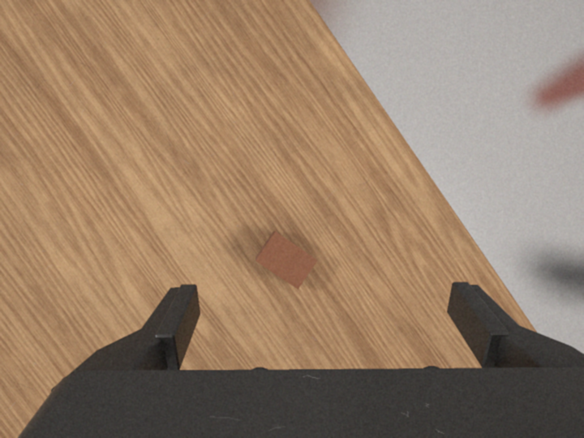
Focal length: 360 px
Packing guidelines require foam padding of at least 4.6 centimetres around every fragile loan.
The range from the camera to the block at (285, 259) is 36.3 centimetres.
